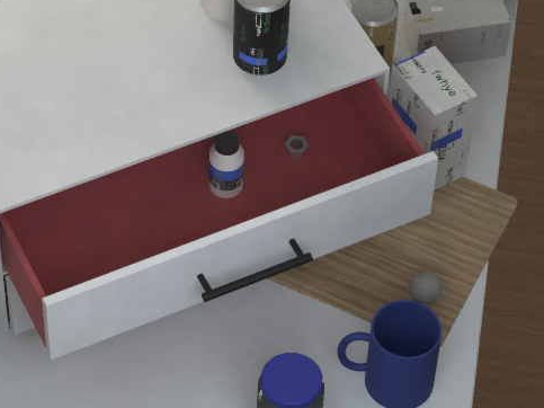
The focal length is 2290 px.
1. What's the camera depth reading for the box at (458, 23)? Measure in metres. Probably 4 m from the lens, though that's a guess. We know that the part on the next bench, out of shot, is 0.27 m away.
3.06 m
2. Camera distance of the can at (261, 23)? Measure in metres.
2.69 m
